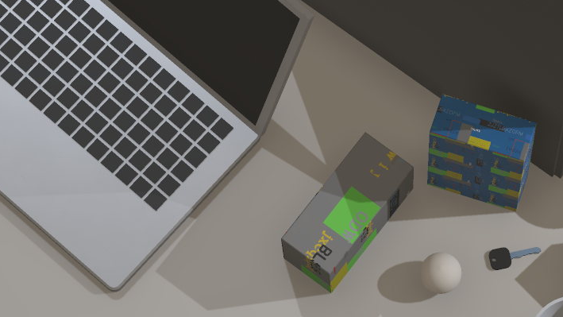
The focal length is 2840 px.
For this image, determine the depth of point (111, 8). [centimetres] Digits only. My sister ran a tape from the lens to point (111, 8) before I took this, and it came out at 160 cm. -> 160
